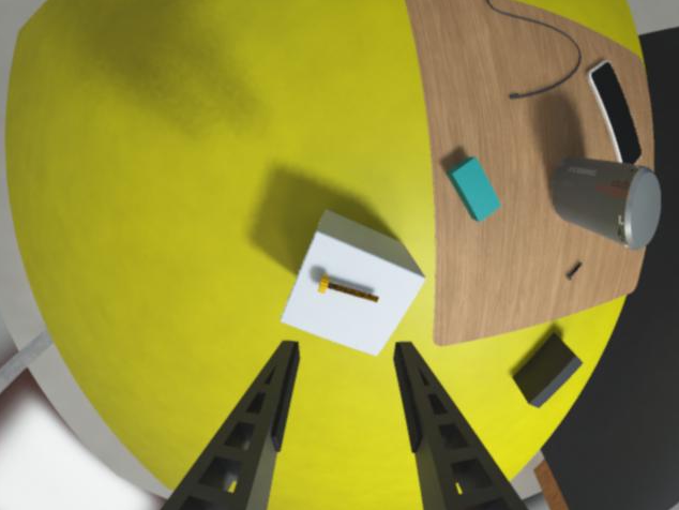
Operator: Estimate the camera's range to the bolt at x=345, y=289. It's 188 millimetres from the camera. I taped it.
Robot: 188 millimetres
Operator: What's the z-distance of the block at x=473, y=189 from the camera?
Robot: 233 millimetres
